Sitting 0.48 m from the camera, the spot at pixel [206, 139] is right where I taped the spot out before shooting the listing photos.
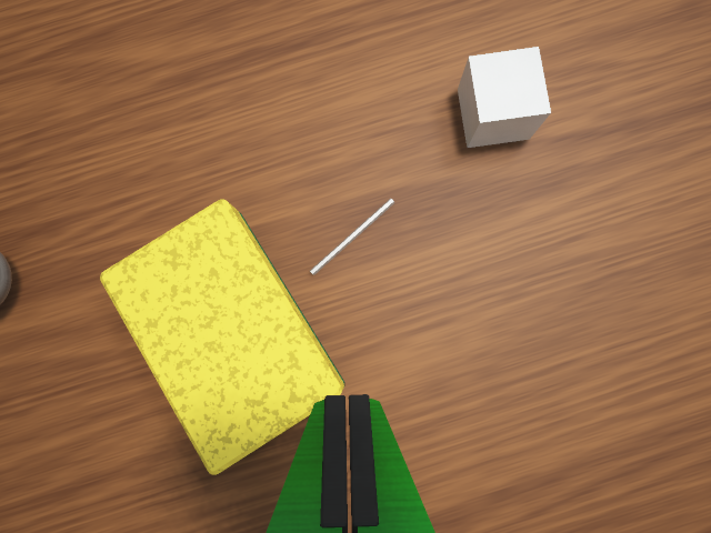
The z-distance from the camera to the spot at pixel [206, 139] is 0.48 m.
